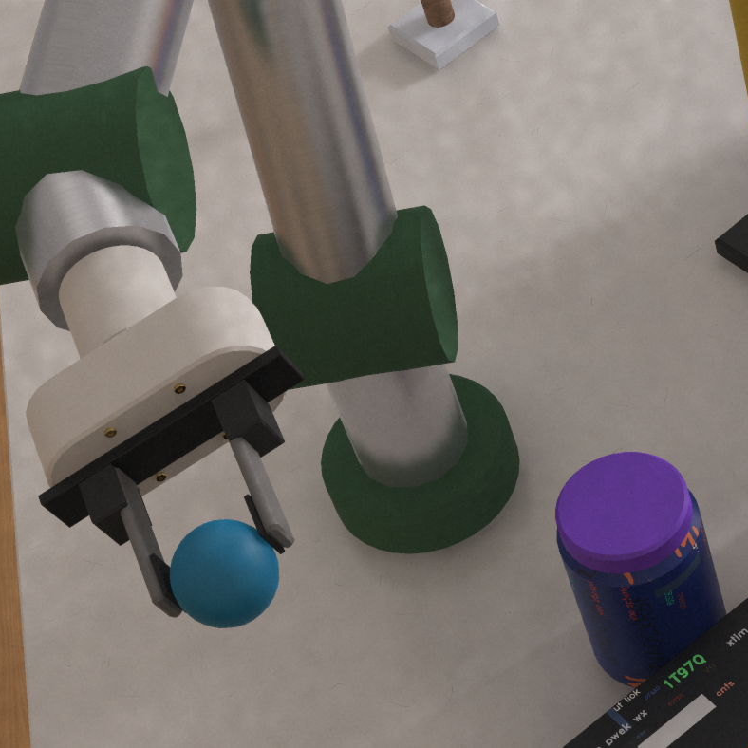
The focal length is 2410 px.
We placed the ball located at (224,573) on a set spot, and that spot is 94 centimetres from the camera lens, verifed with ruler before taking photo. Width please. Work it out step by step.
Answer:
Distance from the camera ≈ 94.0 cm (your figure)
Endpoints: (186, 536), (262, 612)
Span in the image = √((262 − 186)² + (612 − 536)²) = 107 px
Physical span = distance from the camera × span in the image ÷ focal length = 94.0 × 107 ÷ 2410 = 4.2 cm
